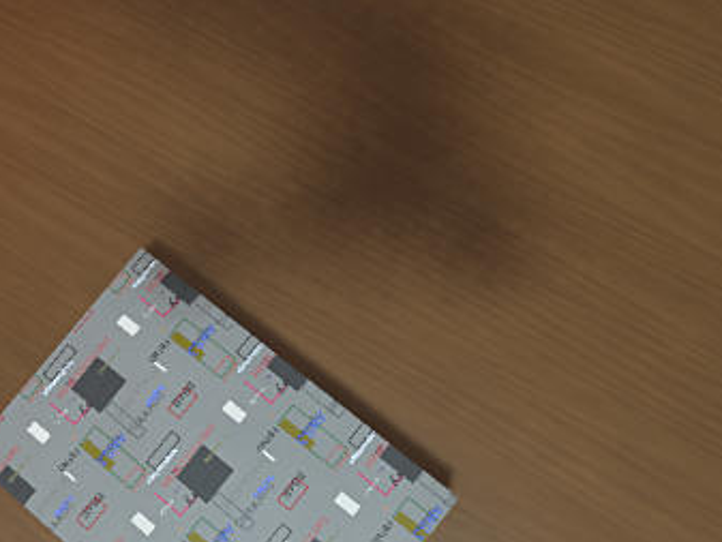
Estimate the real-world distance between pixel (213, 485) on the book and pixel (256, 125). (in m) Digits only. 0.2
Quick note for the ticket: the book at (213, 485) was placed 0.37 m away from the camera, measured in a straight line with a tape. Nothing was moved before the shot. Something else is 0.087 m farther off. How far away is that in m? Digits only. 0.457
